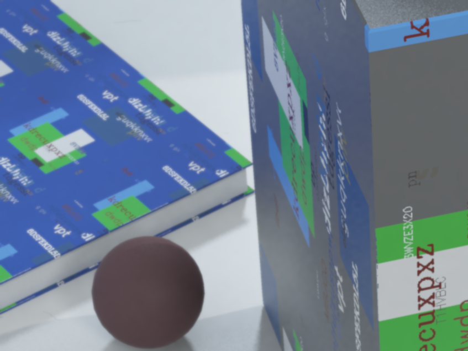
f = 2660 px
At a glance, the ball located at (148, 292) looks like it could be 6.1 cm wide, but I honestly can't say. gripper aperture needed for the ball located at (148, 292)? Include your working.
Distance from the camera ≈ 93.2 cm
Edge pixels: (99, 265), (197, 319)
Apparent size = sqrt((197 - 99)^2 + (319 - 265)^2) = 112 px
Physical size = distance from the camera * apparent size / focal length = 93.2 * 112 / 2660 = 3.9 cm
